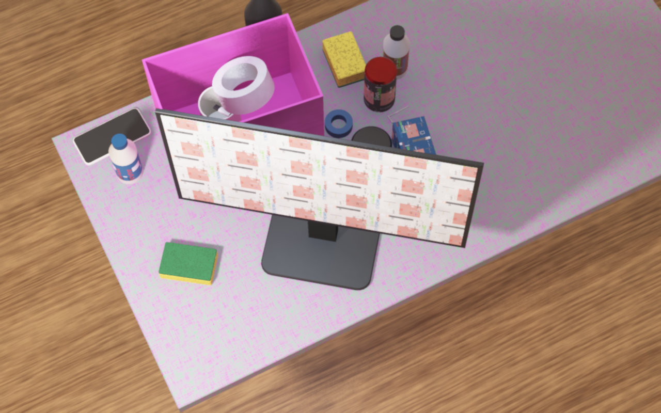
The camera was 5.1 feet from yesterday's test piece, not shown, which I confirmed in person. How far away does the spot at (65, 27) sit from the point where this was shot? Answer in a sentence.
The range from the camera to the spot at (65, 27) is 12.2 feet.

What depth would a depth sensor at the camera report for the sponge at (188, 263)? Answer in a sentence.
The distance between the lens and the sponge at (188, 263) is 8.2 feet.

